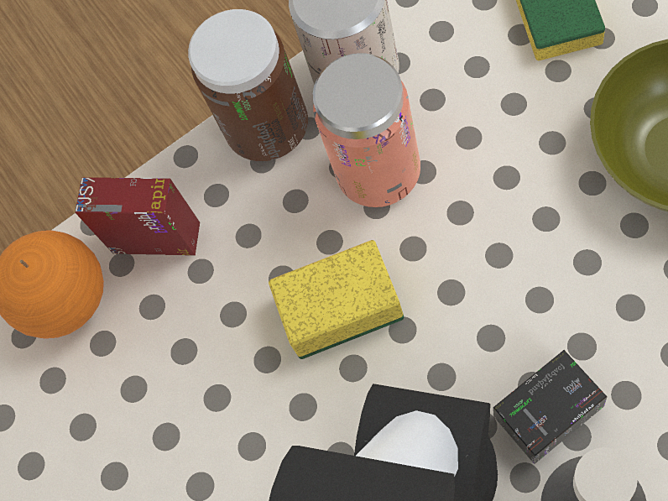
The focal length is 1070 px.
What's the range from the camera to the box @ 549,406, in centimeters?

Looks like 73.9 cm.

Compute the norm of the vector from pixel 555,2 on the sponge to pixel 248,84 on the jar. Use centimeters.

The distance is about 27.3 cm.

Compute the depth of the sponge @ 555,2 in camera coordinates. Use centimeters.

86.8 cm, roughly.

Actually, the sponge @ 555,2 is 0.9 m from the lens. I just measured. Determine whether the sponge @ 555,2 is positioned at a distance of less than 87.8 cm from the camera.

no

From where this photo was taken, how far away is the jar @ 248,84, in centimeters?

80.4 cm.

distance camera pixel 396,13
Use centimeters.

The camera is 95.2 cm from pixel 396,13.

